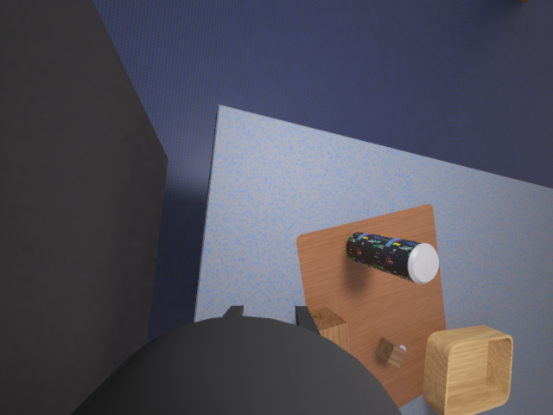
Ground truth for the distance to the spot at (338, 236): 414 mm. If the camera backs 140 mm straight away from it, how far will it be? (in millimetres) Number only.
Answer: 554
